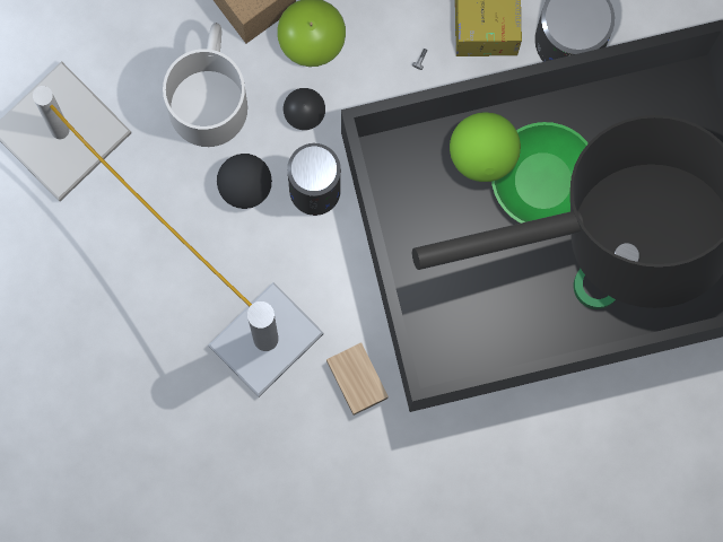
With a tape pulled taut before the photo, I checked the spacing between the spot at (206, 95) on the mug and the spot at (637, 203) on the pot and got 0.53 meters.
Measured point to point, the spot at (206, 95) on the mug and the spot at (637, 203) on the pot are 0.53 meters apart.
